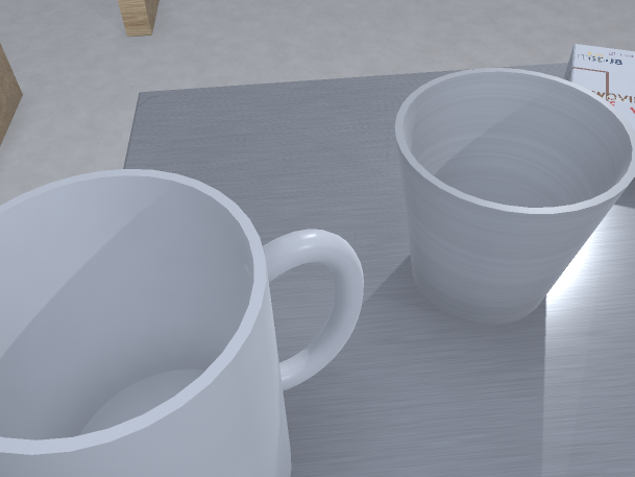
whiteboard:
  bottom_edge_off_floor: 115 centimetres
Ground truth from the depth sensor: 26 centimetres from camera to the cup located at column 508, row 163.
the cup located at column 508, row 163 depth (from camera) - 26 centimetres
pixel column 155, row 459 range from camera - 12 centimetres
